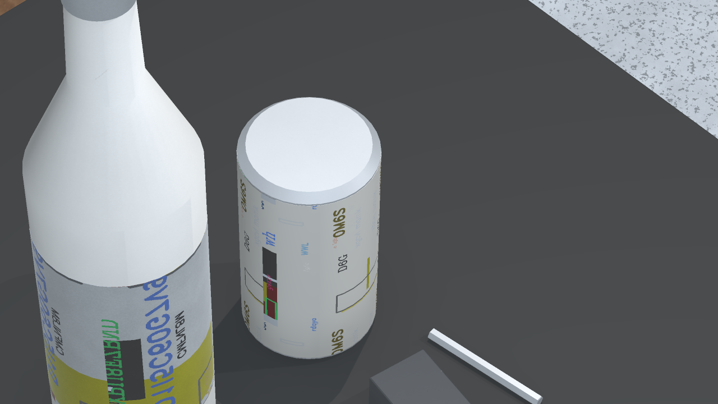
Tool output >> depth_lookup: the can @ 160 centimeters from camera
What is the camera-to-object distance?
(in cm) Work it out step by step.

Distance = 160.0 cm (from the question)
Answer: 160.0 cm
